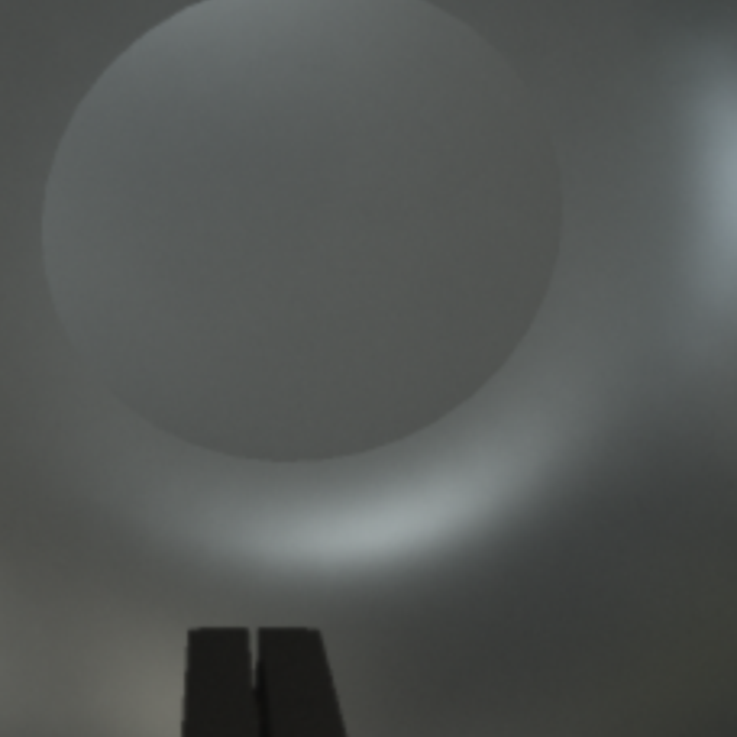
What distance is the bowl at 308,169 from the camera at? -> about 177 millimeters
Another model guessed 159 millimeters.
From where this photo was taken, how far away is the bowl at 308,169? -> about 177 millimeters
